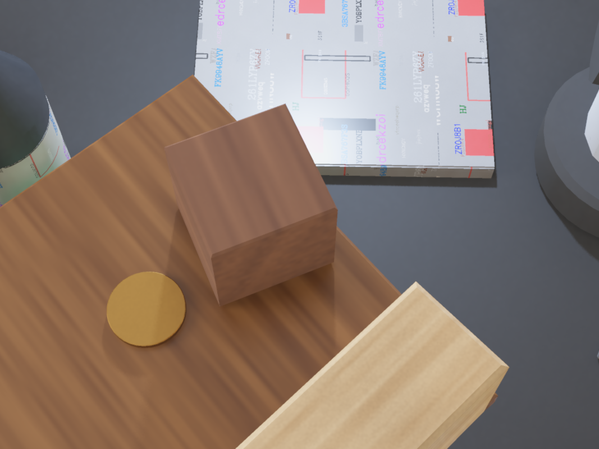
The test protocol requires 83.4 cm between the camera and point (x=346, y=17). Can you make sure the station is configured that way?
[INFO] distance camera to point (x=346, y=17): 66.3 cm
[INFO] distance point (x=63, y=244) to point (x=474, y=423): 33.9 cm
